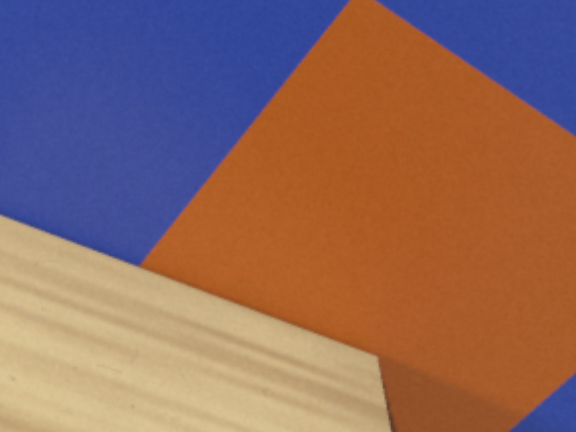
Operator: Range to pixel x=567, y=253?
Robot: 5.1 inches
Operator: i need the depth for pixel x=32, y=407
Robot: 3.9 inches
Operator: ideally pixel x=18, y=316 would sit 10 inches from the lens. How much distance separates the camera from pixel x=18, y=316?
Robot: 4.3 inches
